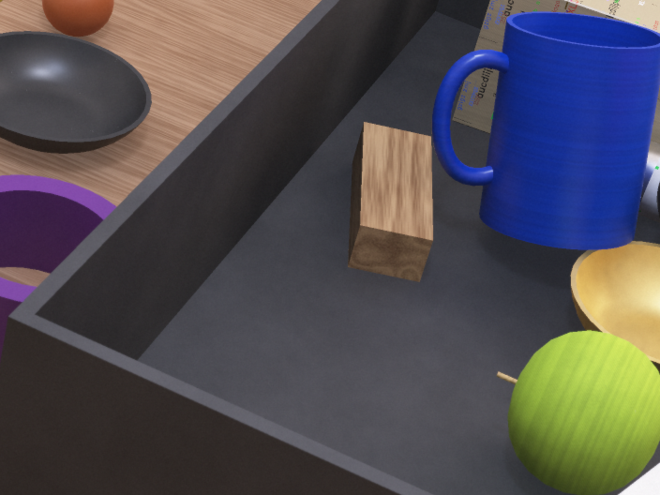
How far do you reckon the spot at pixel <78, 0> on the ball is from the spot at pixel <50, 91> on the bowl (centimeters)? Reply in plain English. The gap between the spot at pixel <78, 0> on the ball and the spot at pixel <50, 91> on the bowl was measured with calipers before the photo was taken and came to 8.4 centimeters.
Straight line: 8.4 centimeters.
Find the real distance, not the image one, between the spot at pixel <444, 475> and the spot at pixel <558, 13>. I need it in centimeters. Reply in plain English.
It comes to 37.6 centimeters.
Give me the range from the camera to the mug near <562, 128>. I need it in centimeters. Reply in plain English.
129.1 centimeters from the camera.
